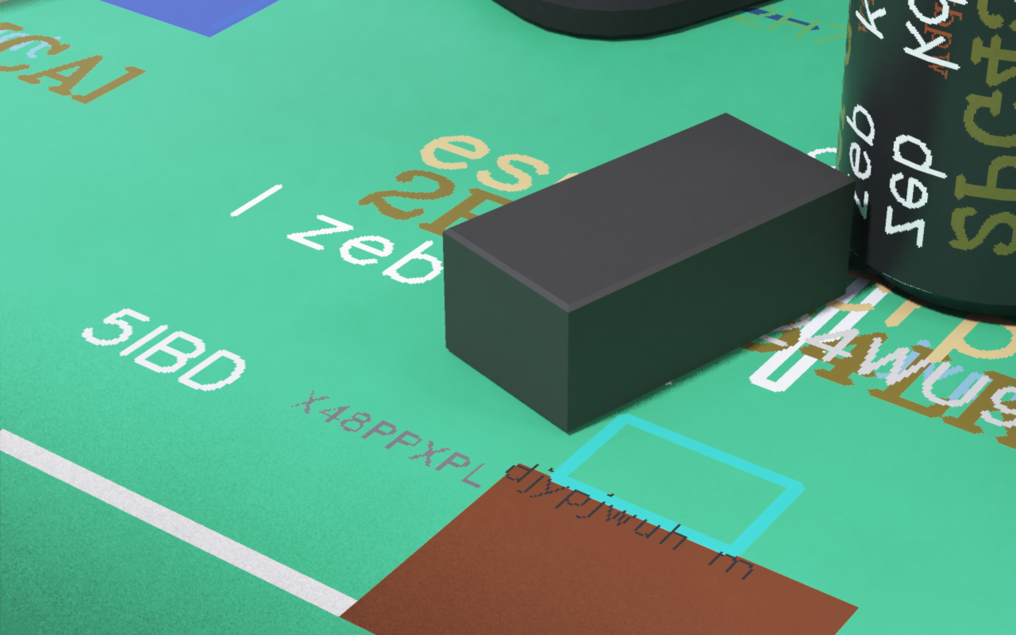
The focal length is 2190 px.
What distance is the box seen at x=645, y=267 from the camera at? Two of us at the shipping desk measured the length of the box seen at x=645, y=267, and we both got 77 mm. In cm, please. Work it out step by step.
Physical size ≈ 7.7 cm, as given
Edges: (453, 353), (855, 185)
Size in the image = √((855 − 453)² + (353 − 185)²) = 436 px
Depth = focal length × physical size ÷ size in the image = 2190 × 7.7 ÷ 436 = 38.7 cm
